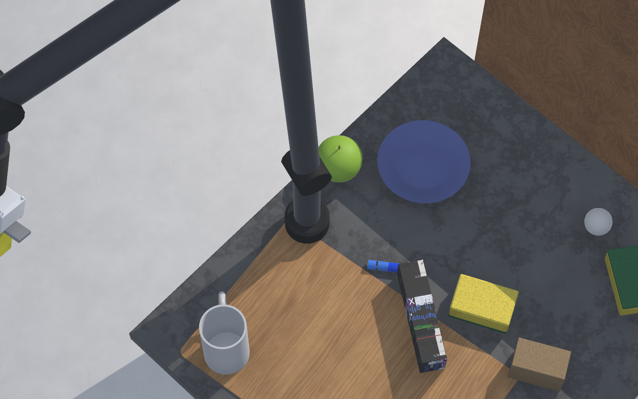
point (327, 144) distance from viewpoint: 2.4 m.
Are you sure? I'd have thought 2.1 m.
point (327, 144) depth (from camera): 2.4 m.
